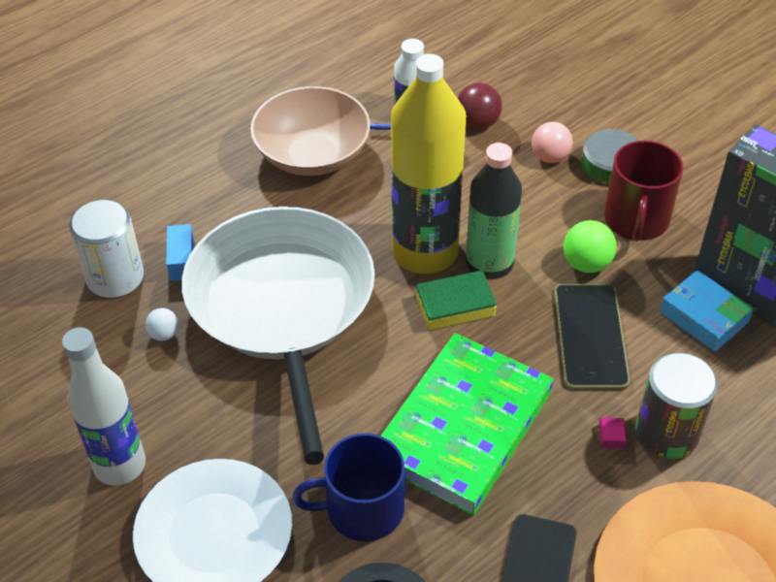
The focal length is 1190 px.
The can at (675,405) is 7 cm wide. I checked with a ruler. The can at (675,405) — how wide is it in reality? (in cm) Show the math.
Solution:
Physical span ≈ 7.0 cm, as given
There's nothing to calculate: the width is 7.0 cm.
